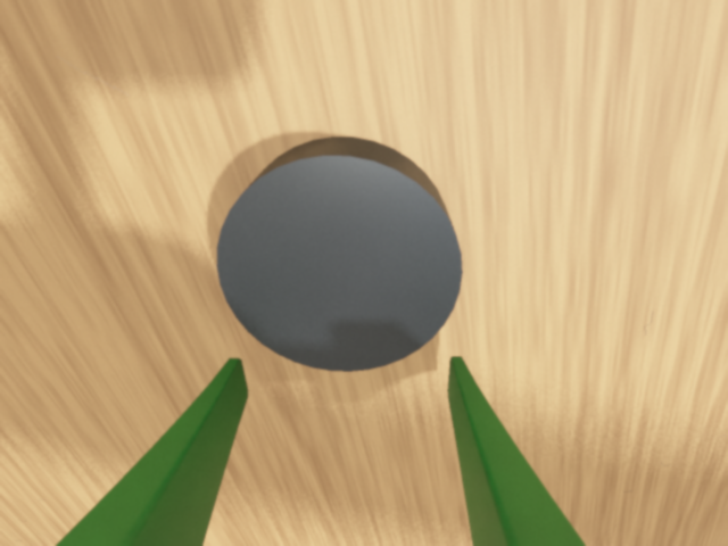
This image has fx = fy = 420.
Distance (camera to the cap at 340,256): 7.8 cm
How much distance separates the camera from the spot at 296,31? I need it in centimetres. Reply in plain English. It's 7.4cm away.
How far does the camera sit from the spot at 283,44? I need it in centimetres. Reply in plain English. It's 7.6cm away.
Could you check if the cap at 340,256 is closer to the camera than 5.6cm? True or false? false
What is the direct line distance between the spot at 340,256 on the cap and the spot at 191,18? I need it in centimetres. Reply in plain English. Straight line: 4.9cm.
